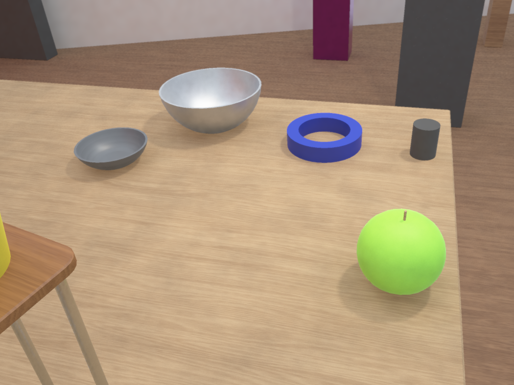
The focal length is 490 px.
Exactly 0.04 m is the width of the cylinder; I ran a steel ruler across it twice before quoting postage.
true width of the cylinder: 0.04 m
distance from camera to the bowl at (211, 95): 0.96 m
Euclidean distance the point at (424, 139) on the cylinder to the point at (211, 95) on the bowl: 0.42 m
